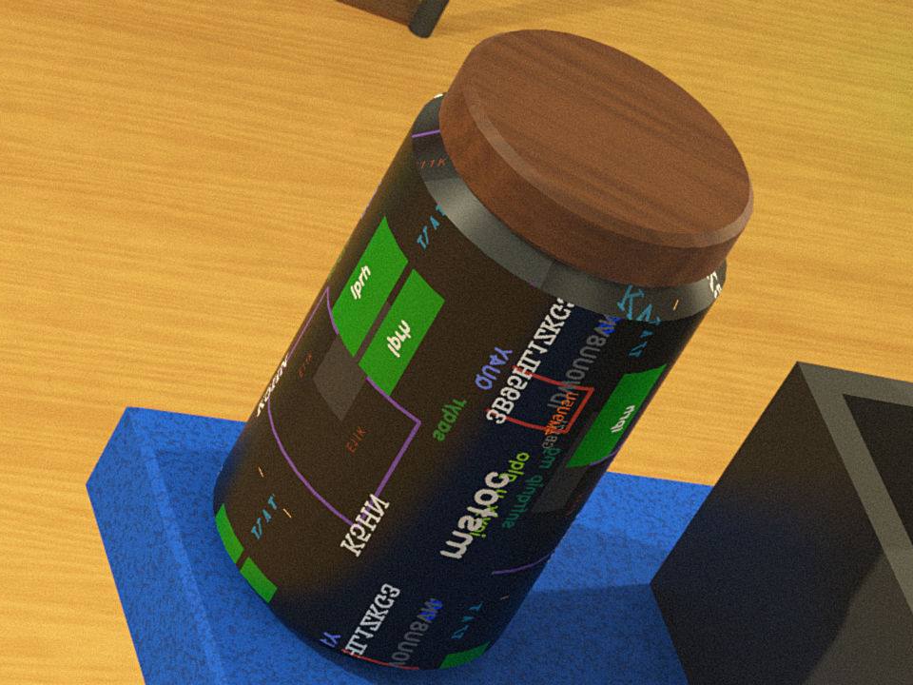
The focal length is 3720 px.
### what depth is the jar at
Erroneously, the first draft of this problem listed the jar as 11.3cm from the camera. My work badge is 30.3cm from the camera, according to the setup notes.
76.9cm

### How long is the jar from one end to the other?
14.5cm

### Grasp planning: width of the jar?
7.3cm

